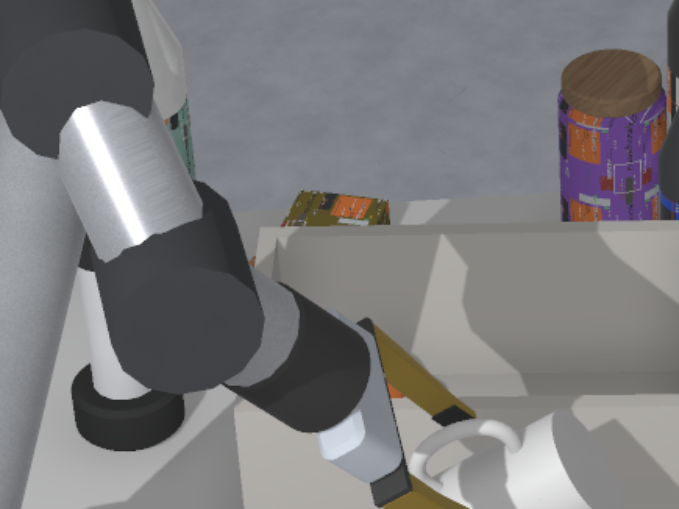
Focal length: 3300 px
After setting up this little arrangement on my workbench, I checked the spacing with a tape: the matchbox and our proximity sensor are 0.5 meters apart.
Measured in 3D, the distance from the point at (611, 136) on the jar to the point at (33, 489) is 0.5 meters.
